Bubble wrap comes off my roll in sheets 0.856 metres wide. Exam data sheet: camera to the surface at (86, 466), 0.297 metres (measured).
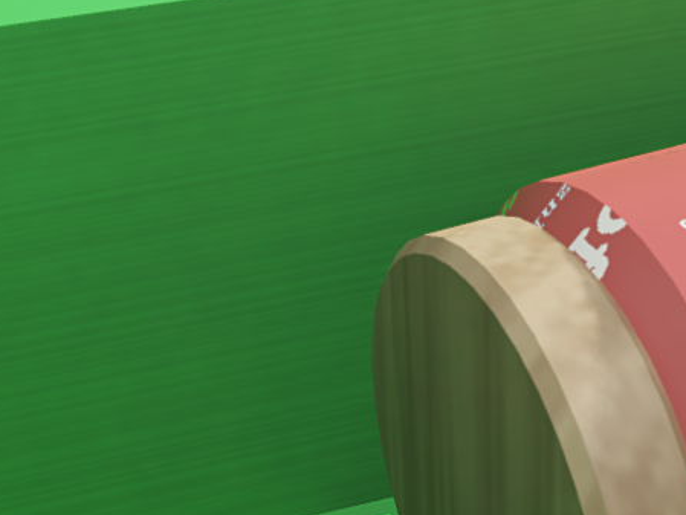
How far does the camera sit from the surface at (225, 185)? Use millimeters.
268 millimetres
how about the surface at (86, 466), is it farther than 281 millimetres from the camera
yes
